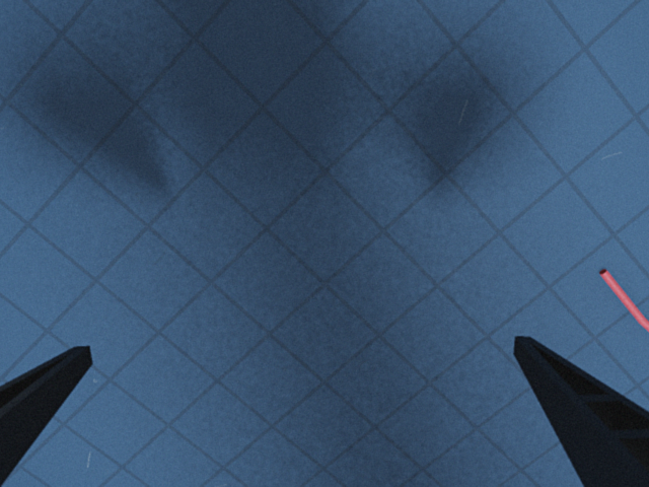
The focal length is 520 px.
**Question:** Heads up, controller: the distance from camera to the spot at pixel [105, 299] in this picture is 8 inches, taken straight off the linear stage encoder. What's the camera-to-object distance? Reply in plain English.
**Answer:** The spot at pixel [105, 299] has a depth from the camera of 8 inches.

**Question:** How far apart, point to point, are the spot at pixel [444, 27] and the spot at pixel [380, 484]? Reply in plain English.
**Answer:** The vector from the spot at pixel [444, 27] to the spot at pixel [380, 484] has a length of 7.3 inches.

